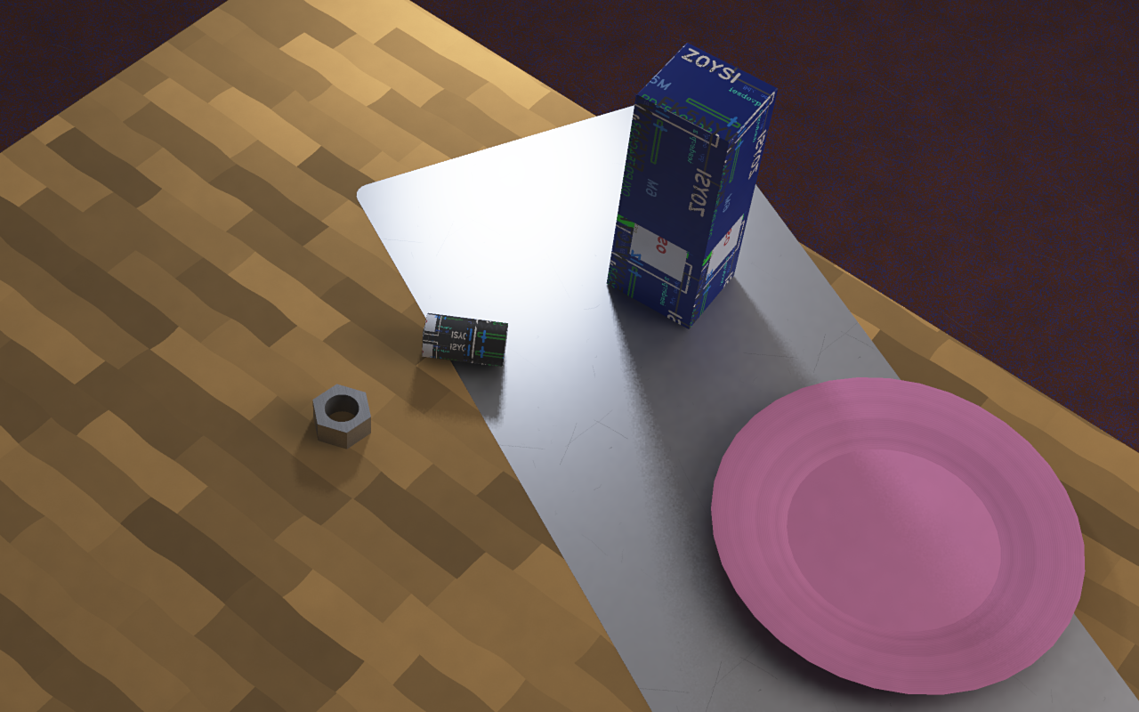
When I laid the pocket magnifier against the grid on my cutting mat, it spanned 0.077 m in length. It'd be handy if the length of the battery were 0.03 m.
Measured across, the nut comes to 0.04 m.
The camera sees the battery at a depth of 1.4 m.
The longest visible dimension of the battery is 0.06 m.
